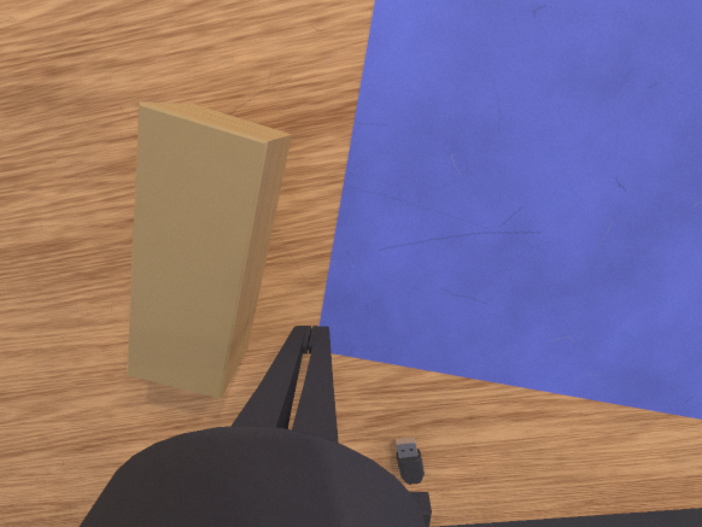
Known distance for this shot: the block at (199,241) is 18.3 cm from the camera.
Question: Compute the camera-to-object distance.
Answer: The depth is 18.3 cm.

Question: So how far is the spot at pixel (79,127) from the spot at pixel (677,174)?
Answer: 35.3 cm

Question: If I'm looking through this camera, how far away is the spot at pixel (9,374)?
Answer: 29.7 cm from the camera.

